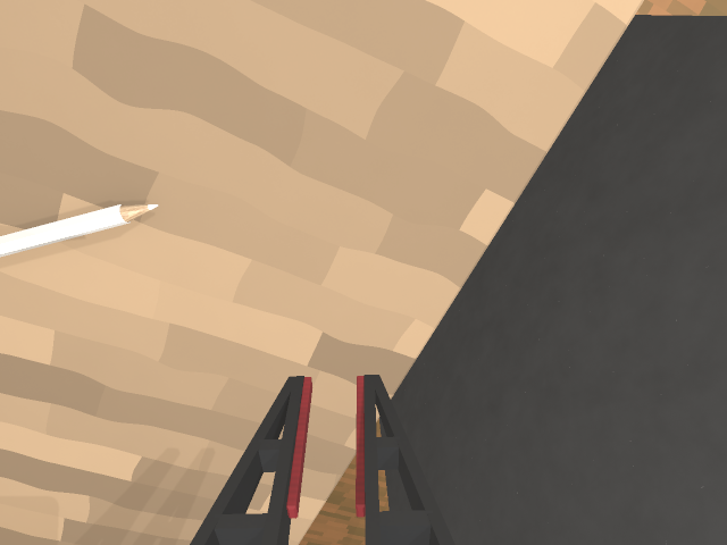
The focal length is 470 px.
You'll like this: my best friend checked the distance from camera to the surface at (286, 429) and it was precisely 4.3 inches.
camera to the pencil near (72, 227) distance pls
approximately 7.4 inches
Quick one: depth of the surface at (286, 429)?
4.3 inches
